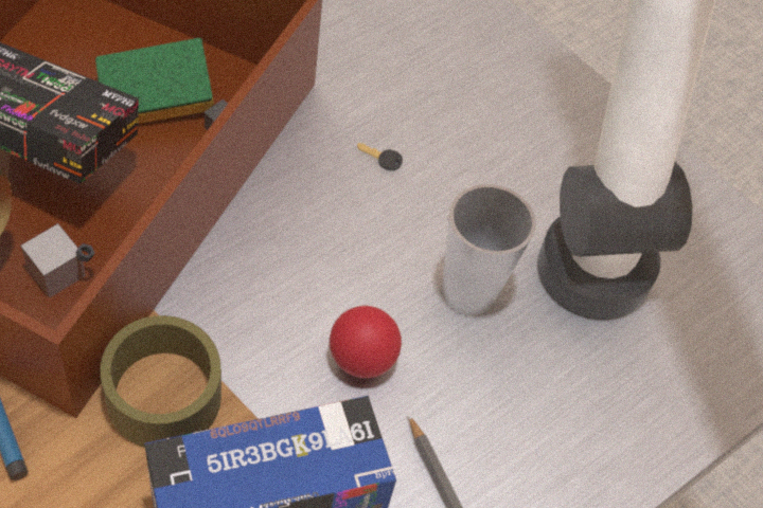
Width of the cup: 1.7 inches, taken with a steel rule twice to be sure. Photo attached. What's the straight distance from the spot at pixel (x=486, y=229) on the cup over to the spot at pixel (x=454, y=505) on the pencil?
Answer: approximately 6.4 inches
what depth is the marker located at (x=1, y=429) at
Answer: approximately 25.5 inches
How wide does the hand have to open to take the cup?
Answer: 1.7 inches
